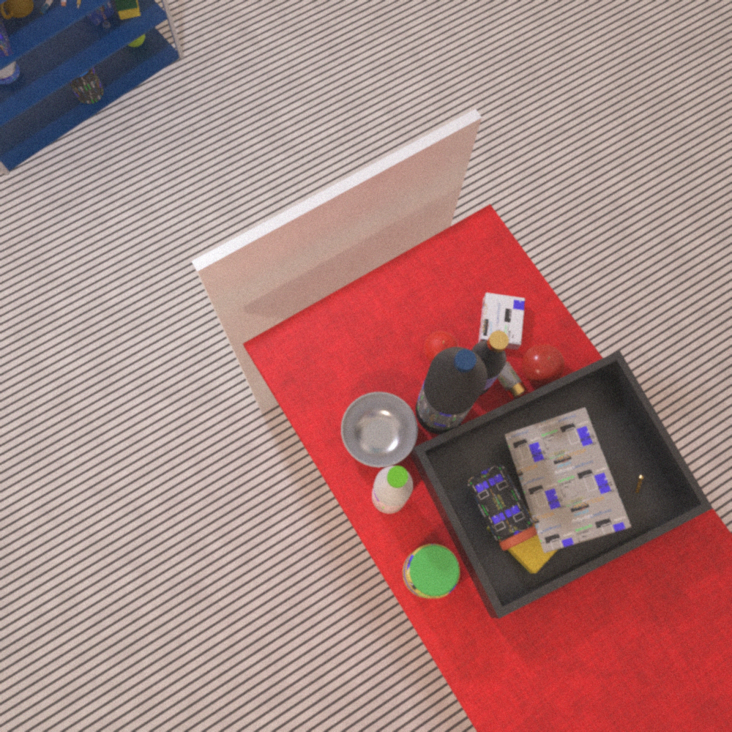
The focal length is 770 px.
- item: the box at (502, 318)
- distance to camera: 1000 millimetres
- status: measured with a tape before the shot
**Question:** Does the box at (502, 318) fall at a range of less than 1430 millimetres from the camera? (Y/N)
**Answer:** Y.

